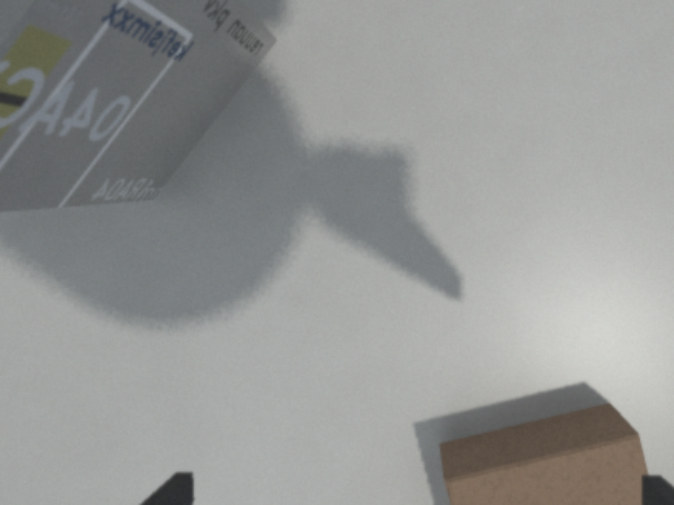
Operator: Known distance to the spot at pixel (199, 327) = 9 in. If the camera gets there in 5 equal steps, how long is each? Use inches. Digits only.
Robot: 1.8
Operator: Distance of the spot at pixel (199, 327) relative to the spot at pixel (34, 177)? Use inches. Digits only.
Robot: 3.9
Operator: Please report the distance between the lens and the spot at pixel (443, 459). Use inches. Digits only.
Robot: 8.2
